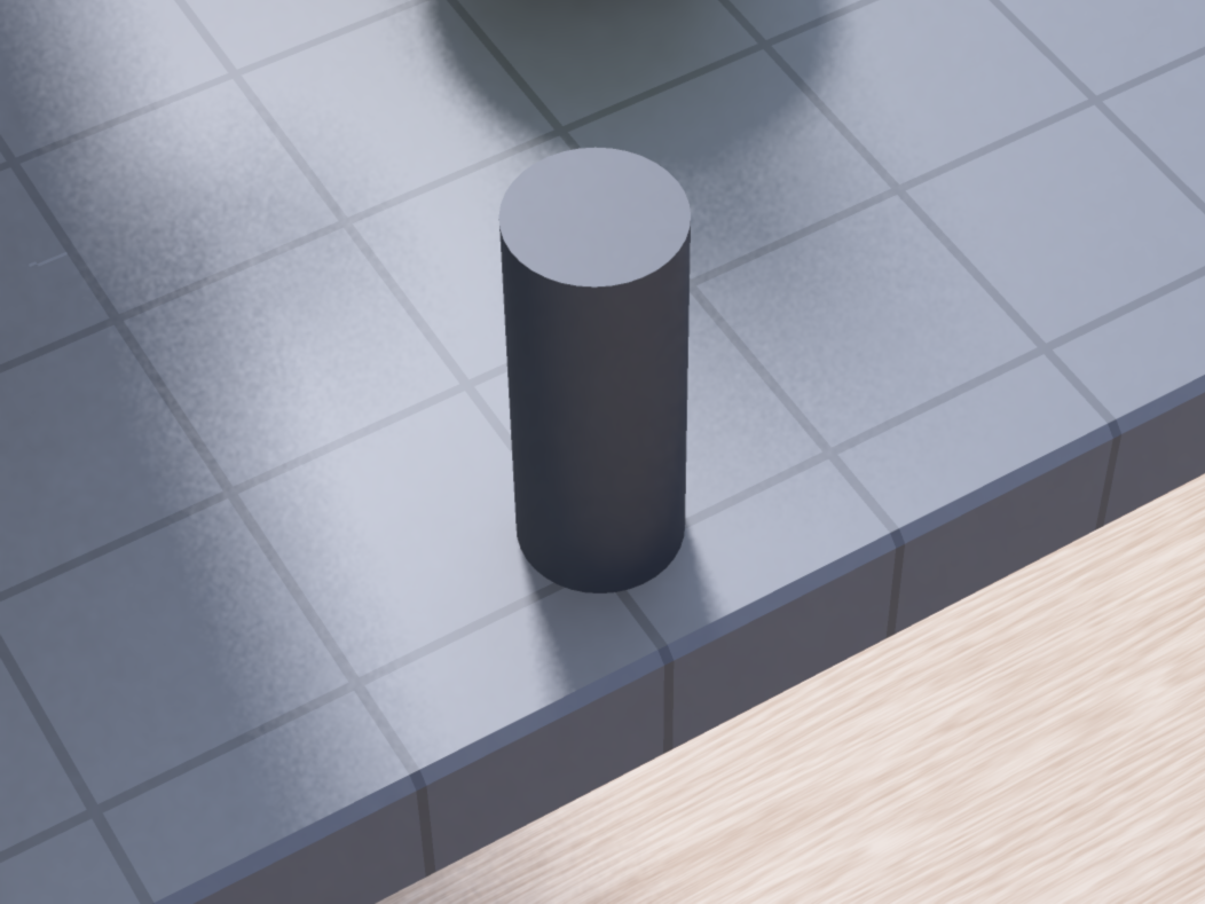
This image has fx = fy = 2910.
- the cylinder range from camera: 0.429 m.
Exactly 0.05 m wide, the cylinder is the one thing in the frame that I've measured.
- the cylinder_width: 0.05 m.
